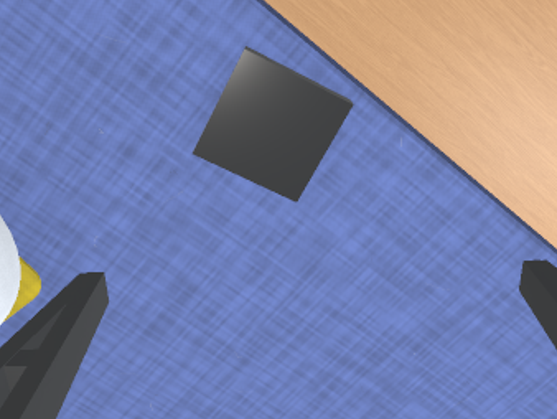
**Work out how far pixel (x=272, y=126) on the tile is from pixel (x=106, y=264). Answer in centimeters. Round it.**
about 10 centimetres

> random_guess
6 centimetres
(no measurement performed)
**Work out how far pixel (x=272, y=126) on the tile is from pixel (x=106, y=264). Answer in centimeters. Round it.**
about 10 centimetres

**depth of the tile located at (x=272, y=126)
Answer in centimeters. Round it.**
about 21 centimetres

